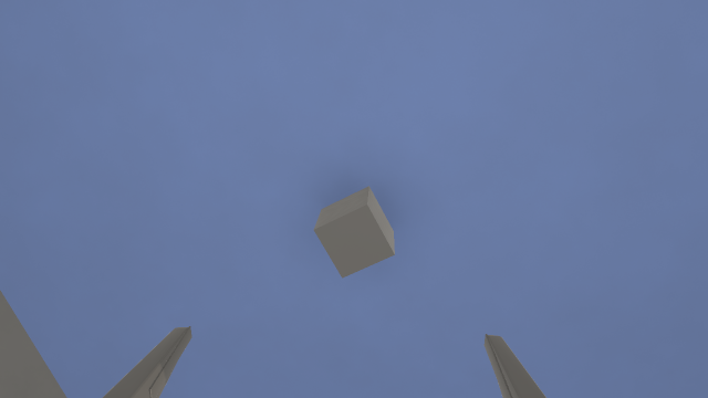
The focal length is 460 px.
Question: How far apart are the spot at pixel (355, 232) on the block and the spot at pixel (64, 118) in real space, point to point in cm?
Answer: 18.6

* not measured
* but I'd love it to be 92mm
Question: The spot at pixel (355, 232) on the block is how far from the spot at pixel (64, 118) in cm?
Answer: 18.6

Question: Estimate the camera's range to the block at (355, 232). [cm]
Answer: 24.8

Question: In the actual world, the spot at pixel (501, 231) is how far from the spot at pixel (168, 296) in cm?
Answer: 22.1

